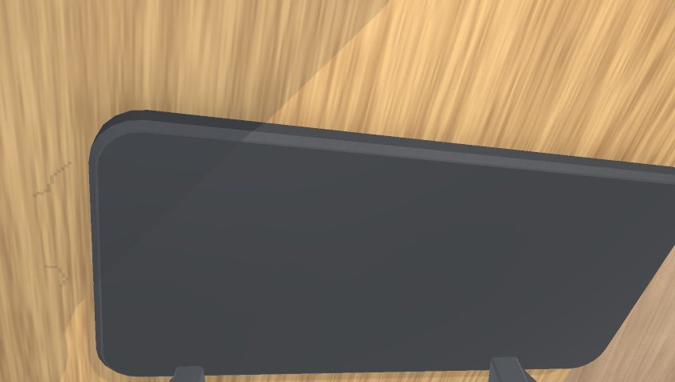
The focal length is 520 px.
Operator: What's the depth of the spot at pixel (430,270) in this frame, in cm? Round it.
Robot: About 14 cm
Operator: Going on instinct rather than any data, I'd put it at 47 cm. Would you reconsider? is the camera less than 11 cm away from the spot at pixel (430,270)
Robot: Nope
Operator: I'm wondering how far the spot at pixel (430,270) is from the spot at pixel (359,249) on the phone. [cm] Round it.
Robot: About 2 cm
